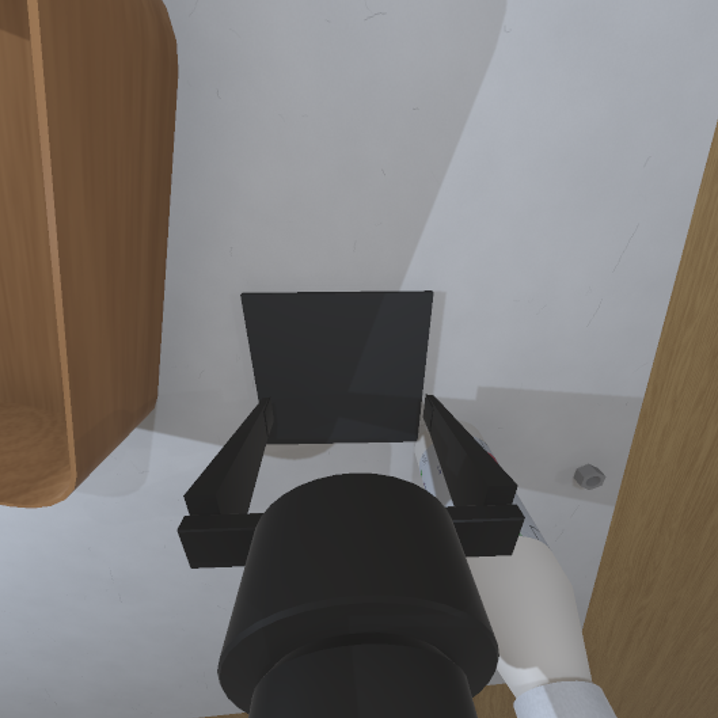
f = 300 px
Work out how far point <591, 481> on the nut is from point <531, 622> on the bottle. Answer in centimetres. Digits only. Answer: 16.5
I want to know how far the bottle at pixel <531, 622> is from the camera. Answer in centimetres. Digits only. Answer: 11.2
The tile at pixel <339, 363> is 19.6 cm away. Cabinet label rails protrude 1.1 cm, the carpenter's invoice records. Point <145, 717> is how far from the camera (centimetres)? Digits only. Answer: 46
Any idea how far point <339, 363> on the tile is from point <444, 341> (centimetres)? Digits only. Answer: 7
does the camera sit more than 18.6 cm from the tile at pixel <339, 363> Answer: Yes.
